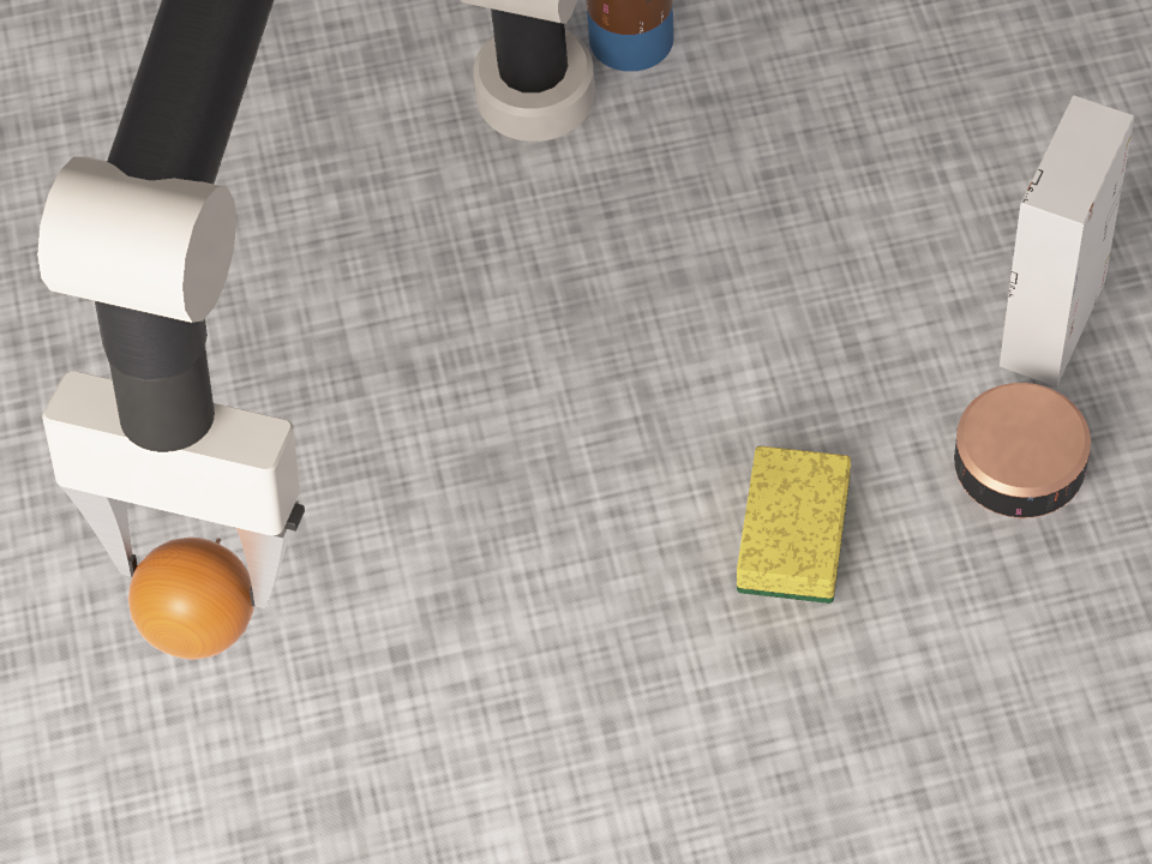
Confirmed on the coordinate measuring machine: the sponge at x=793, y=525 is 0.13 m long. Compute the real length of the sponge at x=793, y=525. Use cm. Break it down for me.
Actual span = 13.0 cm, as given
There's nothing to calculate: the length is 13.0 cm.
